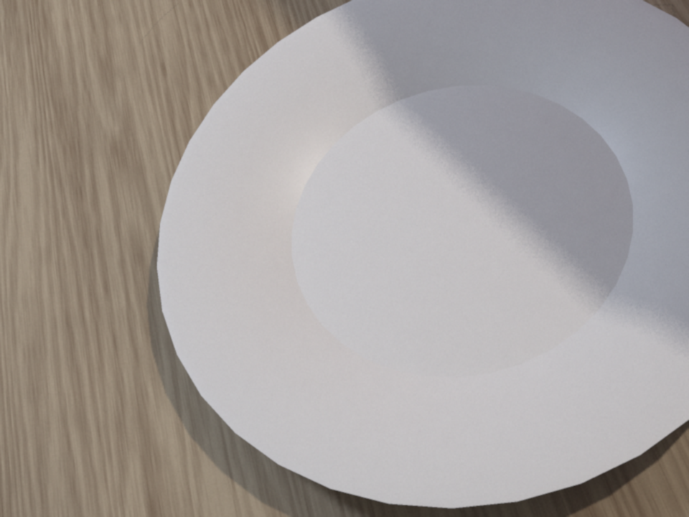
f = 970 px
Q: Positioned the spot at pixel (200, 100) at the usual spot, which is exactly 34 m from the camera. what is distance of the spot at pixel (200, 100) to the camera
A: About 34 centimetres, going by the photo. Is 34 m a typo?
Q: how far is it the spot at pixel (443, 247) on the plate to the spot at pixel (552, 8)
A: 8.8 centimetres.
